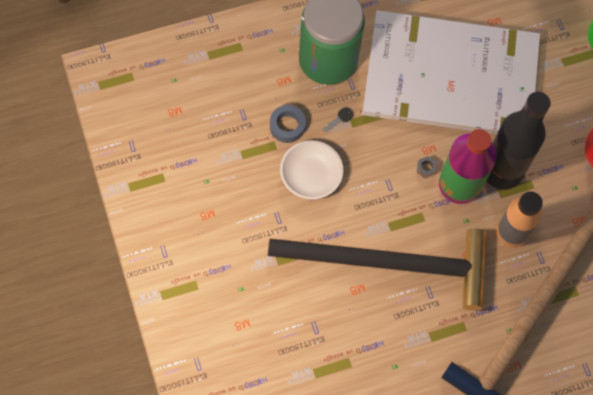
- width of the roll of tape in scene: 0.05 metres
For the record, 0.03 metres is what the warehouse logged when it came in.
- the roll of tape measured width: 0.03 metres
